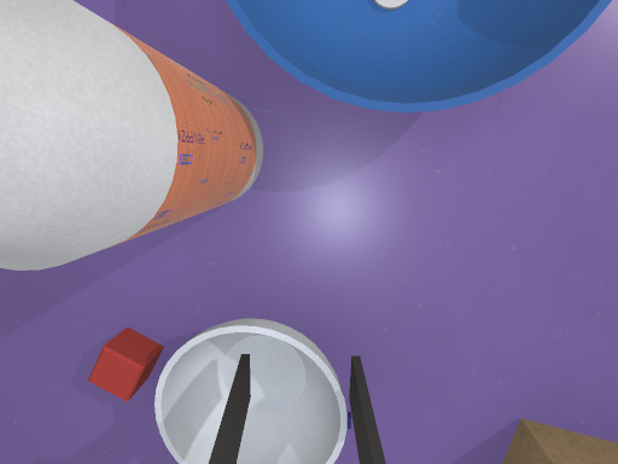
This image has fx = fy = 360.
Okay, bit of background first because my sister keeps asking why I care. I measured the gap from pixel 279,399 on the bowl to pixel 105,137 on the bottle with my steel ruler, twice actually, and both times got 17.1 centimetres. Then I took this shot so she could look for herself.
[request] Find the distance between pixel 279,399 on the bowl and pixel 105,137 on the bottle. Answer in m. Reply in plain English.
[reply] The Euclidean distance from pixel 279,399 on the bowl to pixel 105,137 on the bottle measures 0.171 m.
